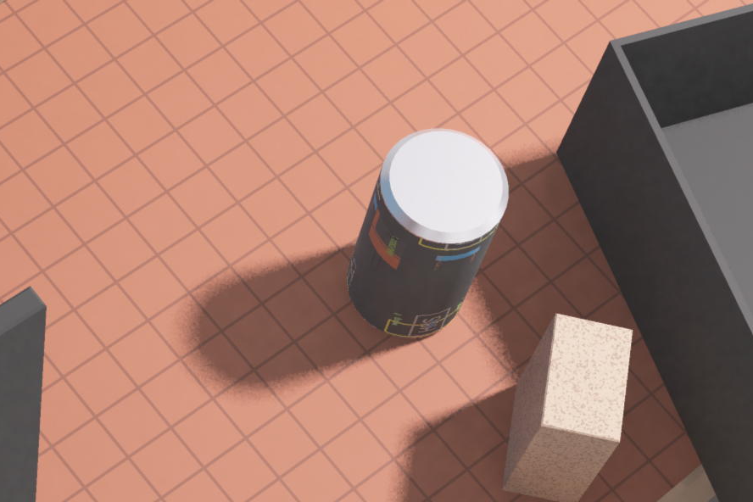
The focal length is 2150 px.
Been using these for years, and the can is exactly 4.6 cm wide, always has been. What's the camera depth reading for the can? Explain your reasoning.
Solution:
Real size ~ 4.6 cm (your figure)
Opposite edges: (368, 208), (482, 257)
Size in pixels = sqrt((482 - 368)**2 + (257 - 208)**2) = 124 px
Depth = focal length * real size / size in pixels = 2150 * 4.6 / 124 = 79.8 cm
